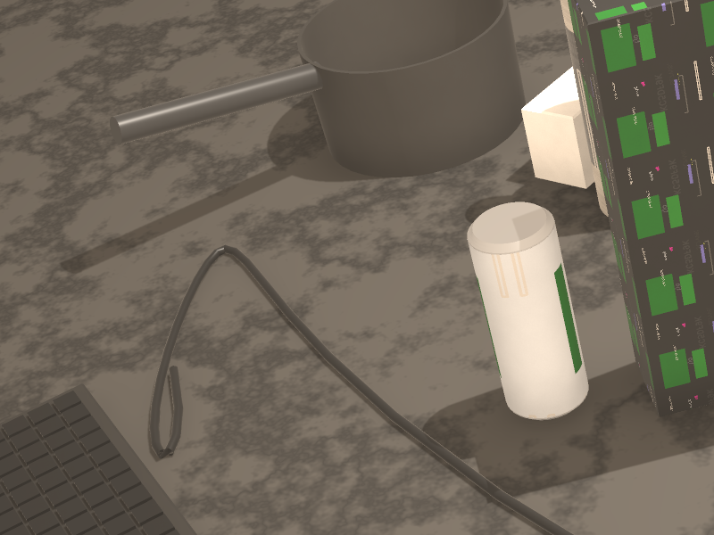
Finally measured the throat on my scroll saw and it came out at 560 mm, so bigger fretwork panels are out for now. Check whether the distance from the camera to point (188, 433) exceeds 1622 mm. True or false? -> False
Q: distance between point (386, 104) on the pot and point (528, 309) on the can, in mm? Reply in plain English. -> Close to 350 mm.
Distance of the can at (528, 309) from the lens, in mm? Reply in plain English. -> Roughly 1113 mm.
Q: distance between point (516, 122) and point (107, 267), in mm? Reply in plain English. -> I get 341 mm.
